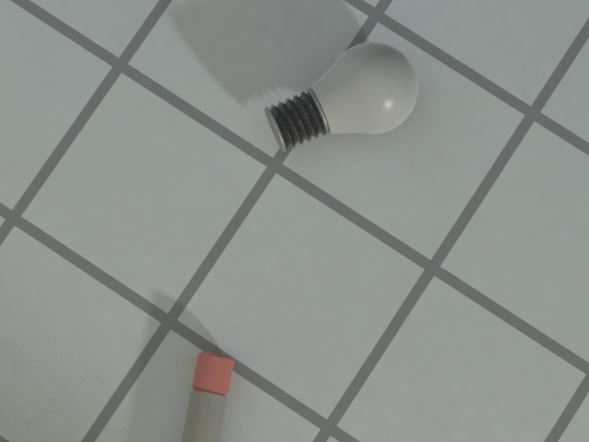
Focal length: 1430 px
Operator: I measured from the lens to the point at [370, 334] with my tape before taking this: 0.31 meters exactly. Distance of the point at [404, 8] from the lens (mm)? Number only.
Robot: 322
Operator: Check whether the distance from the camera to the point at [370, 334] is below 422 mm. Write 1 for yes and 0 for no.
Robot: 1
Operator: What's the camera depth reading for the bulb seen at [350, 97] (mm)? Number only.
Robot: 301
